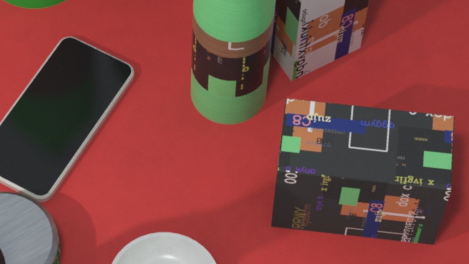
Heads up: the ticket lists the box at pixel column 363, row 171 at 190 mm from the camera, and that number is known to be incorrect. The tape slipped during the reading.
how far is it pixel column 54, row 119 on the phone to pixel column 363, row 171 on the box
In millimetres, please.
258 mm
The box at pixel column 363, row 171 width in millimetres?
124 mm
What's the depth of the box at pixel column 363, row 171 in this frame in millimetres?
1188 mm
